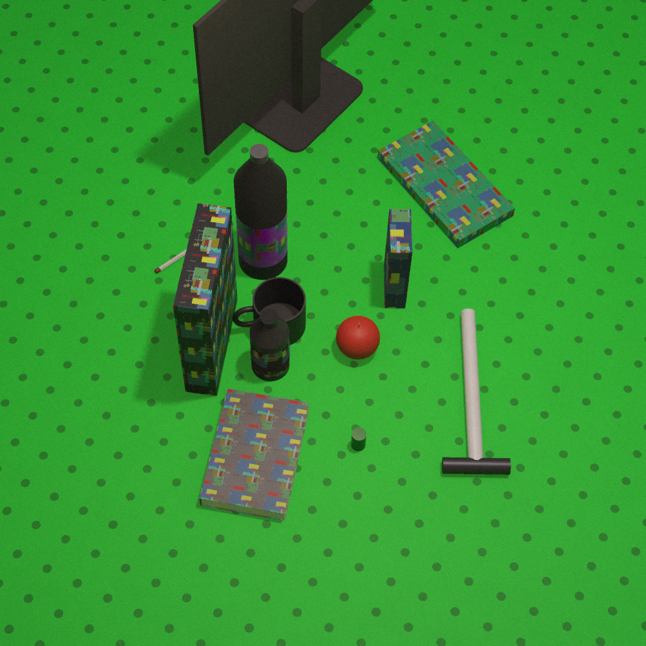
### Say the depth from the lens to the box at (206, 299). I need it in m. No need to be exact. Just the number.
2.1

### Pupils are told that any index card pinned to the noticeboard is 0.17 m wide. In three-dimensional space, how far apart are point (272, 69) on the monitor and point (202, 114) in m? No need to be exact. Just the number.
0.2

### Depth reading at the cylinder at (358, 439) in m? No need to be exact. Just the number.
2.2

